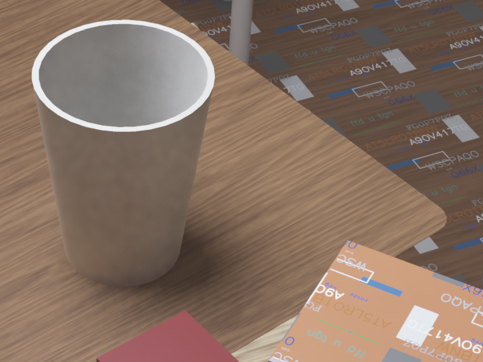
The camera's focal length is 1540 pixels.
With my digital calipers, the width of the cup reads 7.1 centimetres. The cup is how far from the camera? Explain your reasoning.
Real size = 7.1 cm (given)
Endpoints: (43, 136), (196, 167)
Size in the image = √((196 − 43)² + (167 − 136)²) = 156 px
Distance = focal length × real size ÷ size in the image = 1540 × 7.1 ÷ 156 = 70.1 cm
